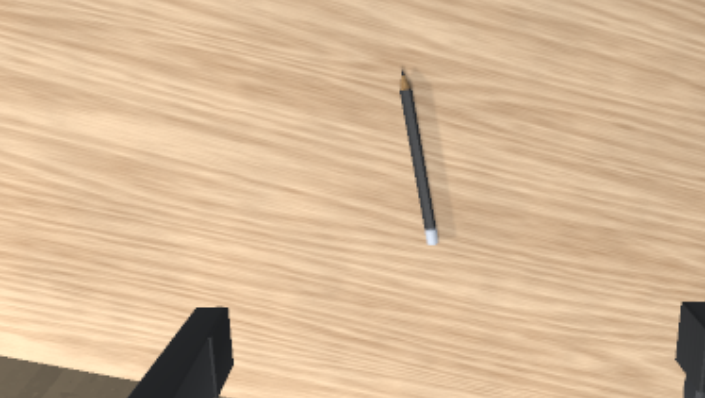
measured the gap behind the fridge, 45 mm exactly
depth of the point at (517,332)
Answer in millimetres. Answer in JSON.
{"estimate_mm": 467}
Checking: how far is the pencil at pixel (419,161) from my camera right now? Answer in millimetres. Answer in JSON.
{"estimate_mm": 423}
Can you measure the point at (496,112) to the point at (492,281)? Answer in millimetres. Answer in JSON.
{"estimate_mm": 118}
